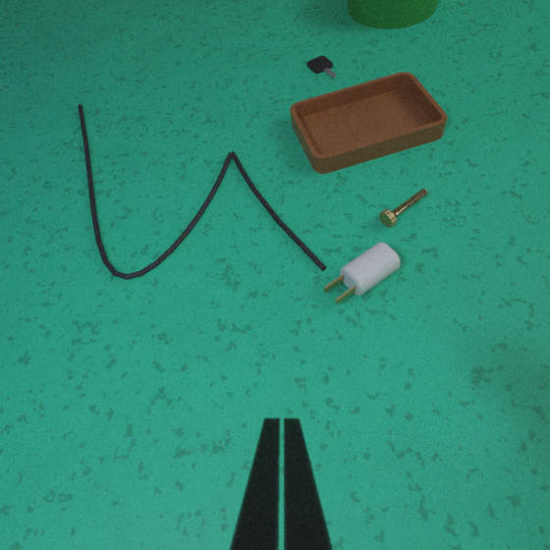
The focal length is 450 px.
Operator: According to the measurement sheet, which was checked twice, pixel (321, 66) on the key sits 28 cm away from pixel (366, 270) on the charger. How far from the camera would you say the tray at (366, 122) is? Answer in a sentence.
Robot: The distance between the lens and the tray at (366, 122) is 43.2 cm.
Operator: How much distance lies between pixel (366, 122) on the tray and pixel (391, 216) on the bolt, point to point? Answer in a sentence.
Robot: A string stretched from pixel (366, 122) on the tray to pixel (391, 216) on the bolt would measure 12.7 cm.
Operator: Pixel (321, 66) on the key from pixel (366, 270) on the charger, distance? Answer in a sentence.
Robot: A straight line from pixel (321, 66) on the key to pixel (366, 270) on the charger would be 28 cm long.
